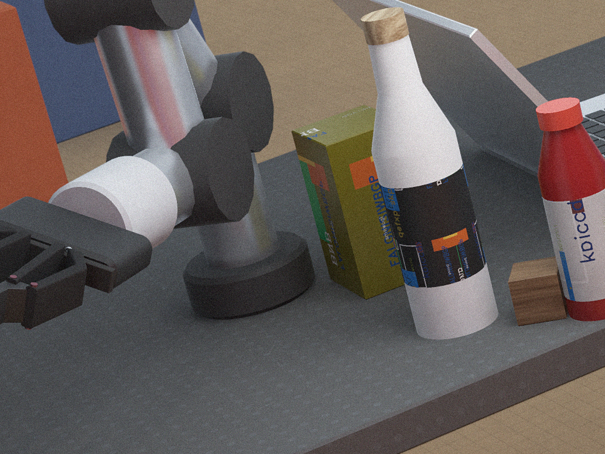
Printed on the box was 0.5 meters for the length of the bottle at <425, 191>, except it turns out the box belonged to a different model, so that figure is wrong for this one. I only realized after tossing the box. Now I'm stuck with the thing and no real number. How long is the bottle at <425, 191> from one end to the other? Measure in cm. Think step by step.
Distance ≈ 155.3 cm
Opposite edges: (380, 10), (461, 336)
Size in the image = √((461 - 380)² + (336 - 10)²) = 336 px
Focal length ≈ 2250 px
True size = distance · size in the image / focal length = 155.3 · 336 / 2250 = 23.2 cm
